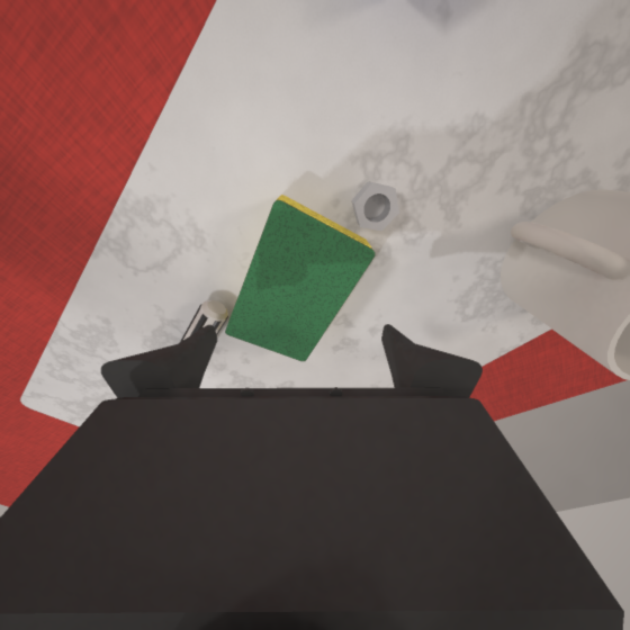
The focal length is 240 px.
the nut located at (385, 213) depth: 159mm
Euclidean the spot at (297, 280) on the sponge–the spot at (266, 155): 78mm
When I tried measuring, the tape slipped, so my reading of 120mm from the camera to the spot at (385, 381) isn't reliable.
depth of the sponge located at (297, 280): 162mm
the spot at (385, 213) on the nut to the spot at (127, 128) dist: 163mm
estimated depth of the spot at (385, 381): 259mm
